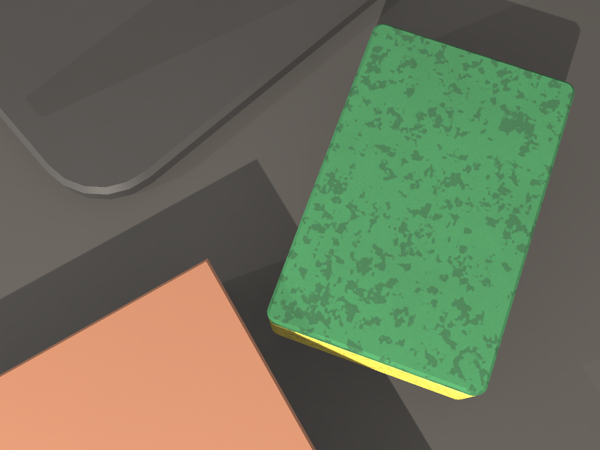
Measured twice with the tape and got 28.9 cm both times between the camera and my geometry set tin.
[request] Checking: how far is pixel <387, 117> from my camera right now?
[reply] Approximately 25.3 cm.
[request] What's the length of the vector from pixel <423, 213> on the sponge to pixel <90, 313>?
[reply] Approximately 11.8 cm.
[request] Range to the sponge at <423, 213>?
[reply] About 24.4 cm.
